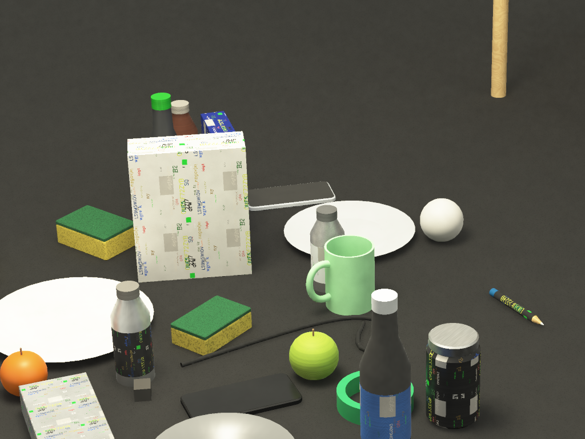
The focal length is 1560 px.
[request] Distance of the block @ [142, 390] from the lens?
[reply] 202 centimetres
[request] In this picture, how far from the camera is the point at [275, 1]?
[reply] 349 centimetres
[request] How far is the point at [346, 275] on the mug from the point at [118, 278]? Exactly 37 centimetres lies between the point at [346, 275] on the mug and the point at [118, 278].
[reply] 37 centimetres
